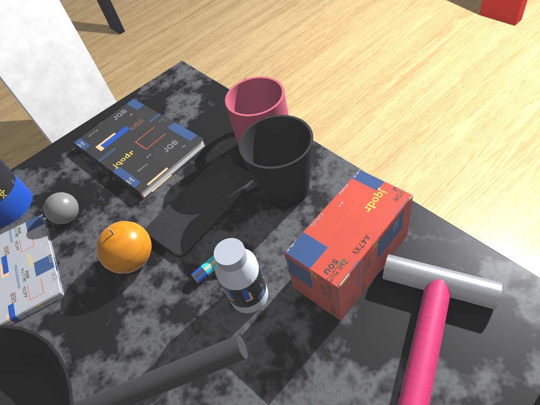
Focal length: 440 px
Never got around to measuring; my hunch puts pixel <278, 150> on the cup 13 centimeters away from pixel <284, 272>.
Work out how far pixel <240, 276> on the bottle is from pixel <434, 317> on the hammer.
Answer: Measured in 3D, the distance from pixel <240, 276> on the bottle to pixel <434, 317> on the hammer is 18.8 centimeters.
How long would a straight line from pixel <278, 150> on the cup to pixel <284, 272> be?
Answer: As the crow flies, pixel <278, 150> on the cup to pixel <284, 272> is 16.1 centimeters.
